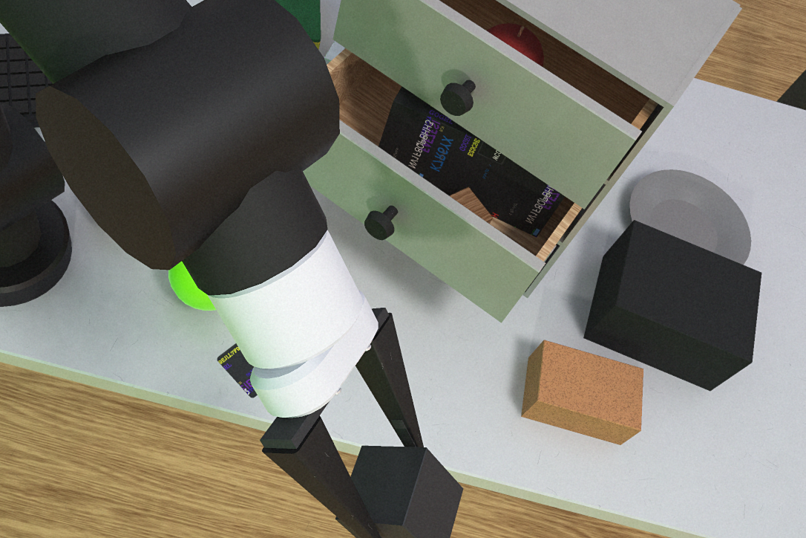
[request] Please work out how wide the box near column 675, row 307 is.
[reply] 6.6 inches or so.
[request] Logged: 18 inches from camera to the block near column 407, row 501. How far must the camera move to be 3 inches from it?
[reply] Going by the figure you gave, it's 15 inches.
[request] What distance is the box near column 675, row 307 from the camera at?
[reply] That's 34.1 inches.
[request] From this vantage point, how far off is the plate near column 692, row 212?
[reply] It's 41 inches away.
